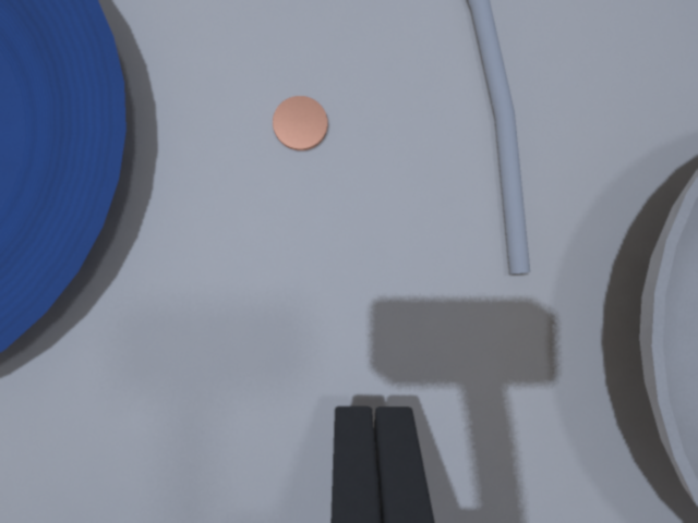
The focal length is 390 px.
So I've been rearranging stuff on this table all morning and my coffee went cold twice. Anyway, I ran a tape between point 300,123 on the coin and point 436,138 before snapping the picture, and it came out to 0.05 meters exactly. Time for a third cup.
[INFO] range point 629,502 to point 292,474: 0.12 meters
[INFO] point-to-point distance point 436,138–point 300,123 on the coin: 0.05 meters
